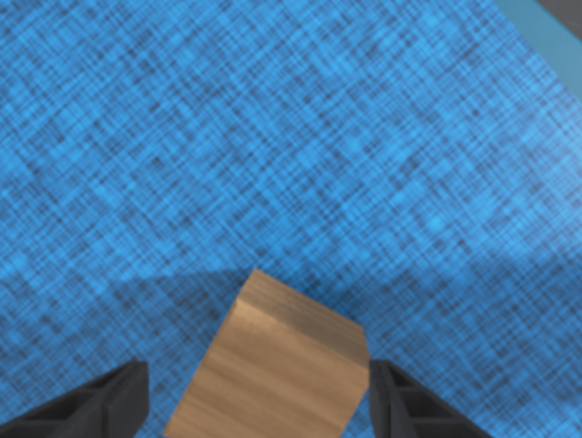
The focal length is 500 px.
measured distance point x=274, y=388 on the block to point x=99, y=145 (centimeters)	12
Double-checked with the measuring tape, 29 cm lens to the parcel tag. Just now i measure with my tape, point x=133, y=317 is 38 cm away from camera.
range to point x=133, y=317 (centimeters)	38
